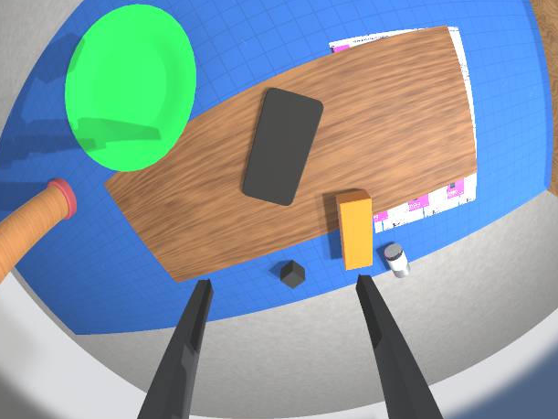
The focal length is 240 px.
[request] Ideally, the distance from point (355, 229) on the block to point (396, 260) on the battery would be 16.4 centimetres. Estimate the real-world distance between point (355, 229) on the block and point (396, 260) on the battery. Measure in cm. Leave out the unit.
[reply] 10.6
